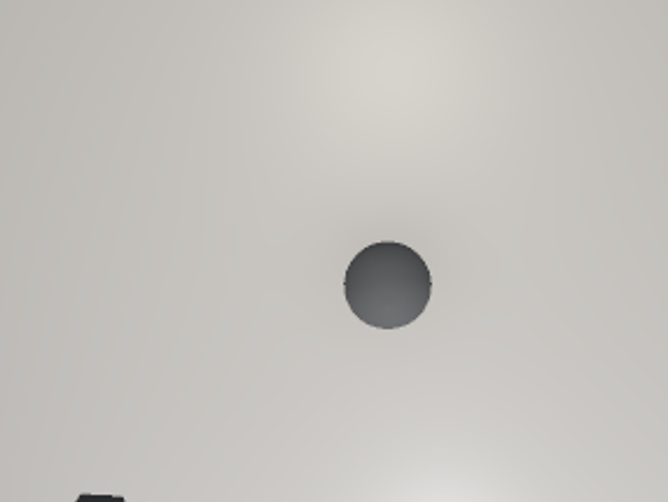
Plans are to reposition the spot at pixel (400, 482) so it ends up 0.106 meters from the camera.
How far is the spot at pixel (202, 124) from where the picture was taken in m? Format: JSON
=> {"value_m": 0.326}
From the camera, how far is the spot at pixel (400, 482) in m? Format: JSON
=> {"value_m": 0.392}
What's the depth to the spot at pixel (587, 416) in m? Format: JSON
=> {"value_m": 0.367}
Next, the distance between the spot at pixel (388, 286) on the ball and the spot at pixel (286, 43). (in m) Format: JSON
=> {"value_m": 0.116}
